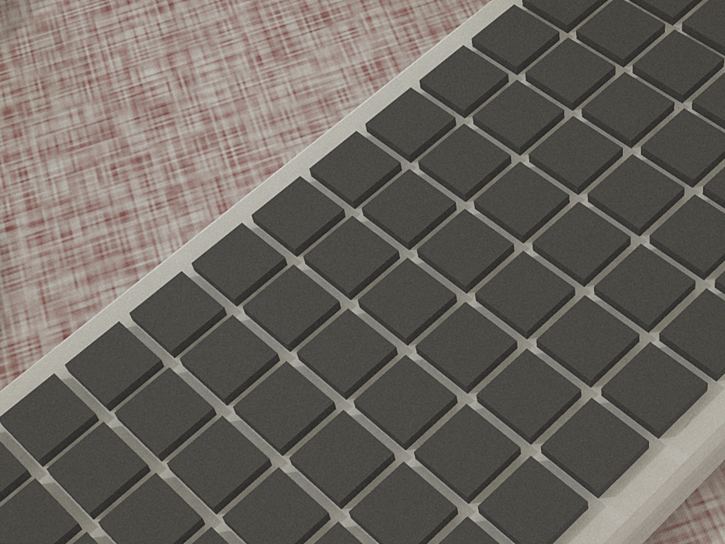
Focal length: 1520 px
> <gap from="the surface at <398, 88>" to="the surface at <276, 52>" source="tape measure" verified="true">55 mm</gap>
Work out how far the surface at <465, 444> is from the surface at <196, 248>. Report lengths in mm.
roughly 97 mm
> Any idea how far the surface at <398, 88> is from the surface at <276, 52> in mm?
55 mm
